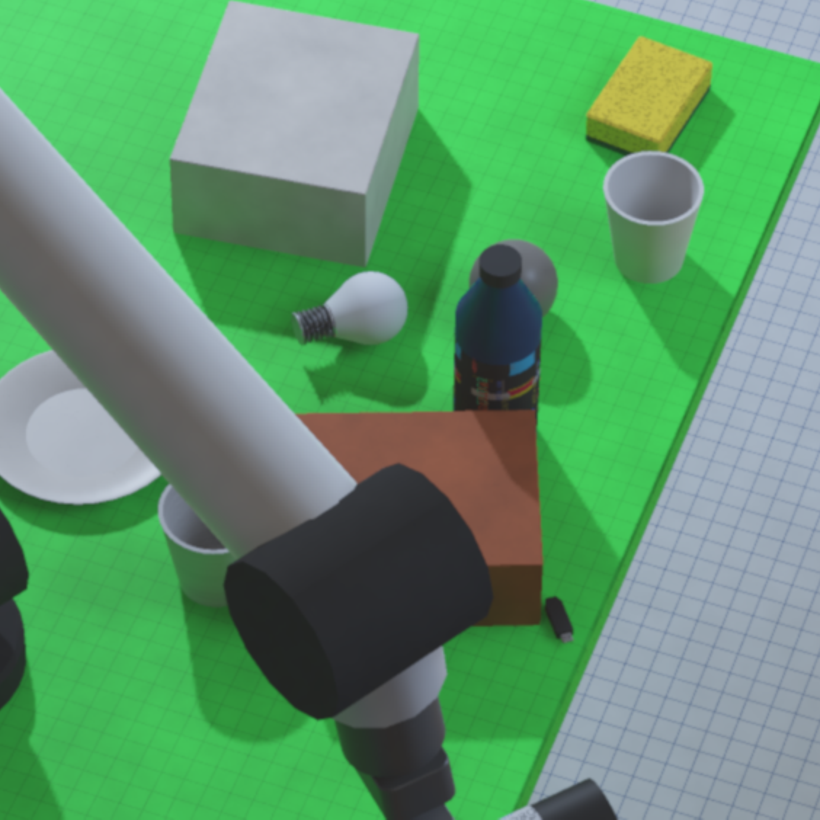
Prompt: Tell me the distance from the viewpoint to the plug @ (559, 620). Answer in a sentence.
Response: Relative to the camera, the plug @ (559, 620) sits at a depth of 3.17 m.

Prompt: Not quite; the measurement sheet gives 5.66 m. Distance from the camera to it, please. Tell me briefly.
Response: The depth of the plug @ (559, 620) is 5.66 m.

